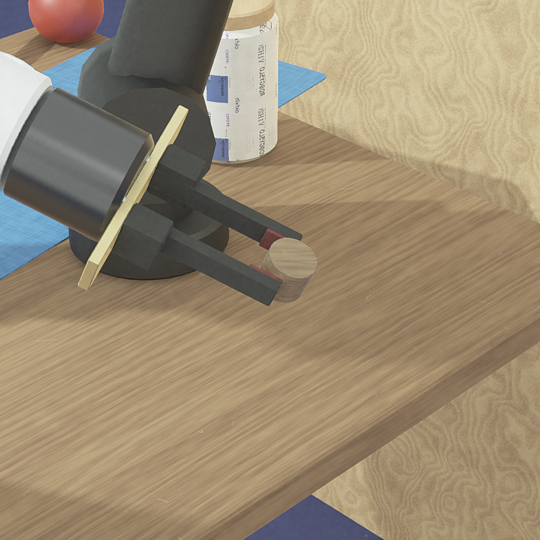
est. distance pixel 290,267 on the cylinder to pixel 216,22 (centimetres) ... 42
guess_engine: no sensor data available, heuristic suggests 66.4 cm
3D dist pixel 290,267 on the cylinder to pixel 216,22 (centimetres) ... 42
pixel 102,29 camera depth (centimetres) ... 367.3
